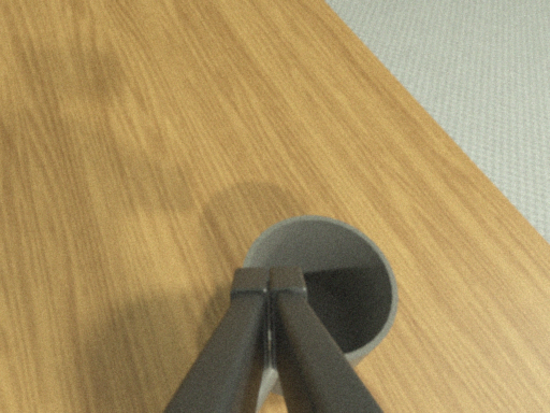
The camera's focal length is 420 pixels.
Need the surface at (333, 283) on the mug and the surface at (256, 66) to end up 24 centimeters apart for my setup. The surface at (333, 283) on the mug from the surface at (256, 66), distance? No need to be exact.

25 centimeters.

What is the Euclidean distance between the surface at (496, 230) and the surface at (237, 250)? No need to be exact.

21 centimeters.

